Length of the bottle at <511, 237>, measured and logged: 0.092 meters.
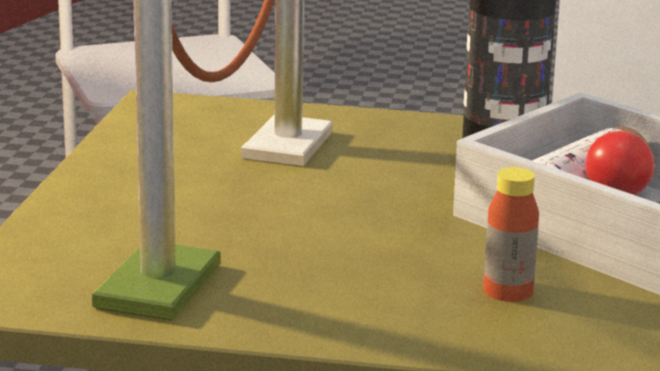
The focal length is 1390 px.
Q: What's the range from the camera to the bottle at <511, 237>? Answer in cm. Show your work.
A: Actual size = 9.2 cm (your figure)
Edges: (507, 301), (516, 167)
Size in pixels = sqrt((516 - 507)^2 + (301 - 167)^2) = 134 px
Depth = focal length * actual size / size in pixels = 1390 * 9.2 / 134 = 95.4 cm
